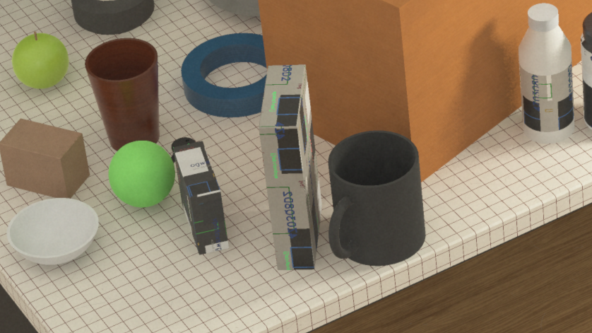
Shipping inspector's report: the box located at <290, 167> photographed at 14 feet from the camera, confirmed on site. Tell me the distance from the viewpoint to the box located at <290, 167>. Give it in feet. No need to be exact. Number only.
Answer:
14
